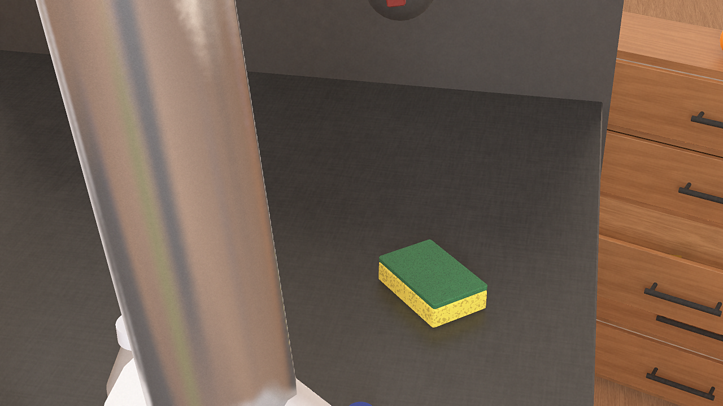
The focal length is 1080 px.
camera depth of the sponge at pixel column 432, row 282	1029 millimetres
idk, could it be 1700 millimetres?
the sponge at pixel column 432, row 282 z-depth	1029 millimetres
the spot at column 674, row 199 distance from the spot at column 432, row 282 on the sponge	1134 millimetres
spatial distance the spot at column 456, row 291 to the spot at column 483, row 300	34 millimetres
